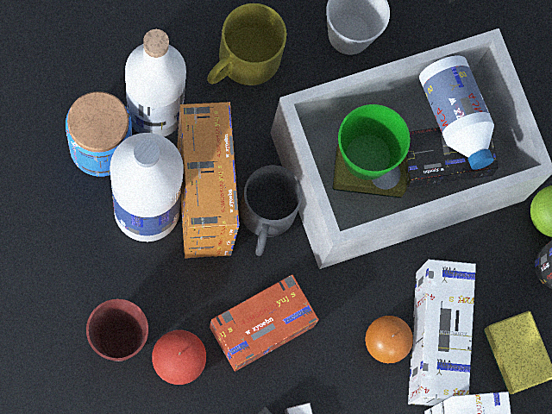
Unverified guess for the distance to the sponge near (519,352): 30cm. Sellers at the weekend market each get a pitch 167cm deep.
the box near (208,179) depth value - 194cm
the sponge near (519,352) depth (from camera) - 210cm
